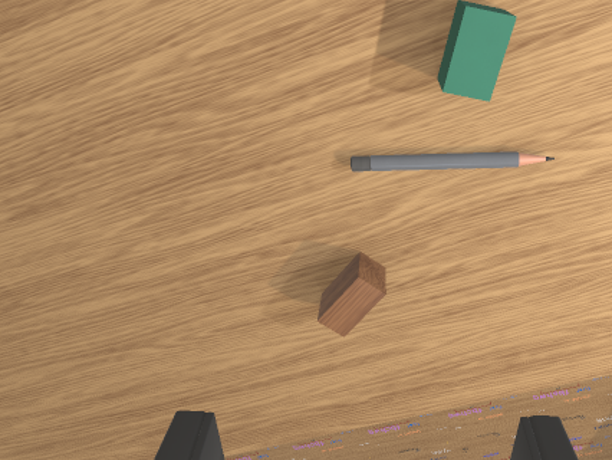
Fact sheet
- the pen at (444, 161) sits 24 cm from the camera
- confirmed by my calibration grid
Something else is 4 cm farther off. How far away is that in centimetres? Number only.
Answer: 28
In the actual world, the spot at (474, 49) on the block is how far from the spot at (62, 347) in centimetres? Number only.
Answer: 31.5
